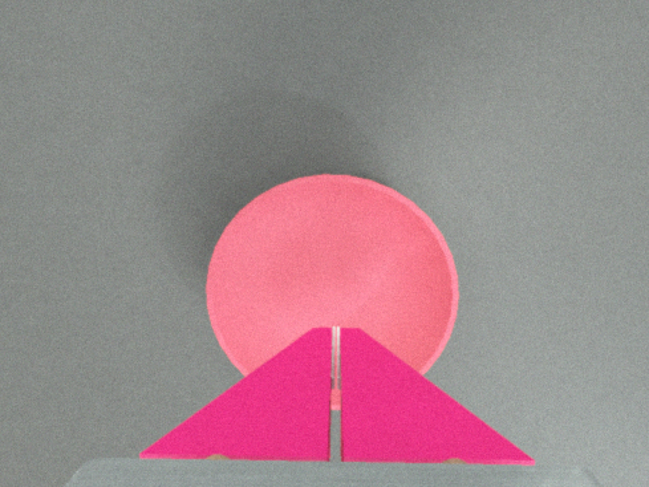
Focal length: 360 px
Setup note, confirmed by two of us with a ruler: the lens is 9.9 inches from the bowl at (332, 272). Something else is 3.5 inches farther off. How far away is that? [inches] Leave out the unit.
13.4
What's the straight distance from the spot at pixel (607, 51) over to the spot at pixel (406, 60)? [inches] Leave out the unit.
4.7
